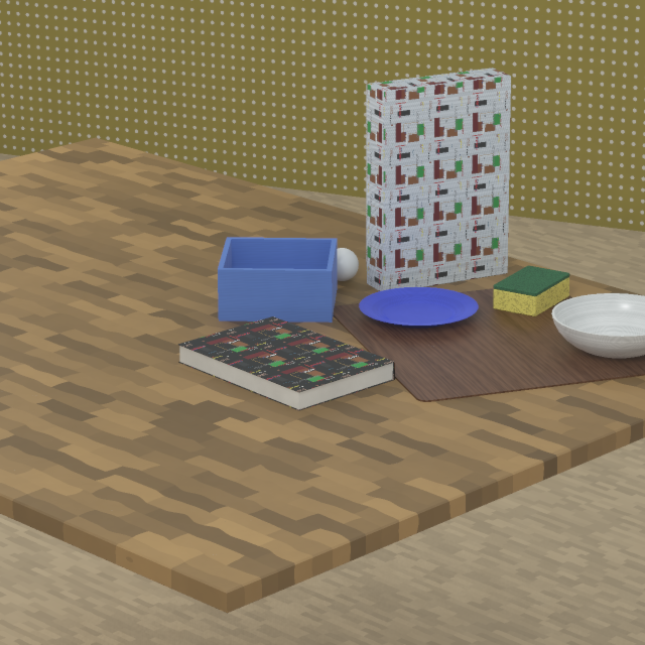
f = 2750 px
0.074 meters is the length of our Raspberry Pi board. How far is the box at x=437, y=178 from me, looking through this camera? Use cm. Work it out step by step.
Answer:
Actual size ≈ 31.3 cm
Edge pixels: (438, 75), (438, 284)
Apparent size = 284 - 75 = 209 px
Distance = focal length · actual size / apparent size = 2750 · 31.3 / 209 = 411.8 cm
